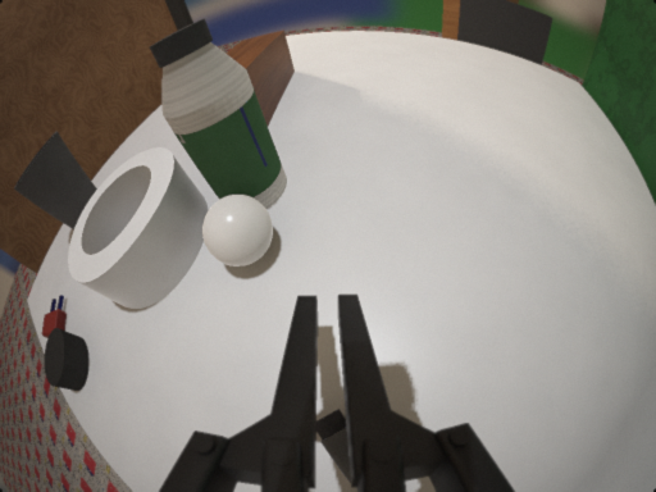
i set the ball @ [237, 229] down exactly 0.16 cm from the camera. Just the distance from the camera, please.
It looks closer to 11.6 cm, so I'd double-check that 0.16 cm.
